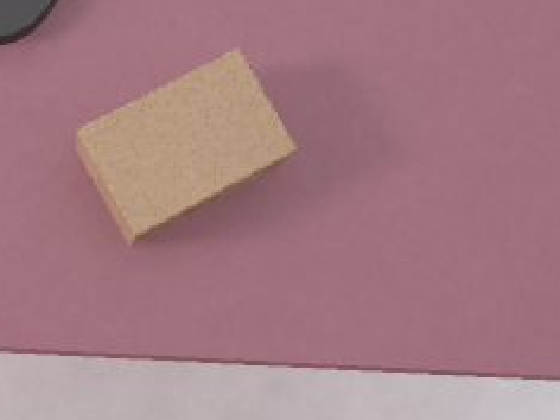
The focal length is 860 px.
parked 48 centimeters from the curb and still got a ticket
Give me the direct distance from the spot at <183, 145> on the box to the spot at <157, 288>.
The distance is about 6.4 centimeters.
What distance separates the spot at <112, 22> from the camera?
Maybe 37.3 centimeters.
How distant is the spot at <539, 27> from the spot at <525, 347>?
About 14.9 centimeters, straight-line.
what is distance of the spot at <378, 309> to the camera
That's 38.2 centimeters.
